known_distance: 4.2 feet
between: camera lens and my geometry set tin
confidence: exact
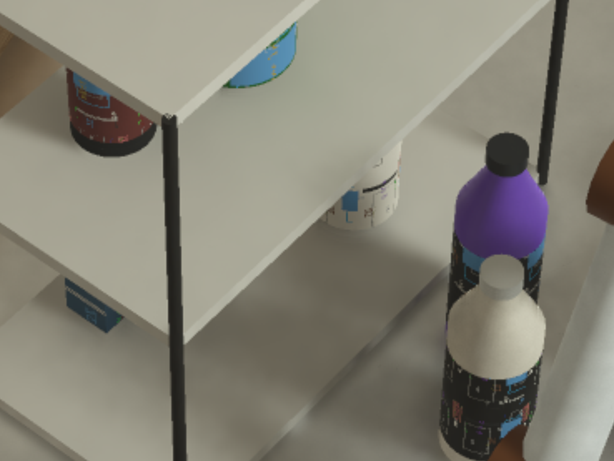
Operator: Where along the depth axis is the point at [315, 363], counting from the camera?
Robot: Around 7 feet
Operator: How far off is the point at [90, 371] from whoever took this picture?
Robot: Around 7 feet
